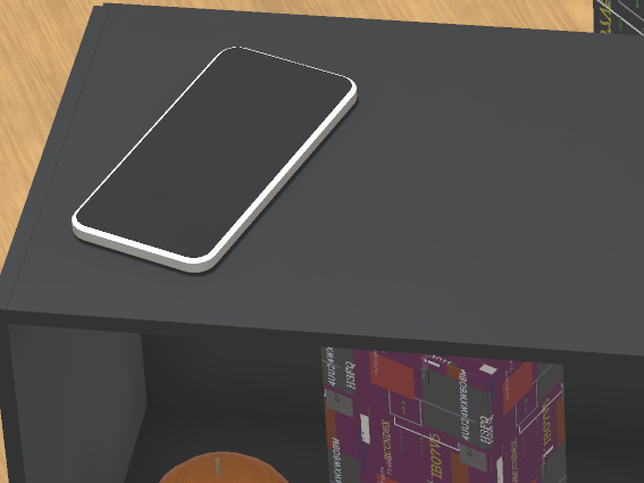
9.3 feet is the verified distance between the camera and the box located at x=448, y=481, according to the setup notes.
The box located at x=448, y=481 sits 9.3 feet from the camera.
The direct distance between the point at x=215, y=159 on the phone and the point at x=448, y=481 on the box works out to 0.7 feet.
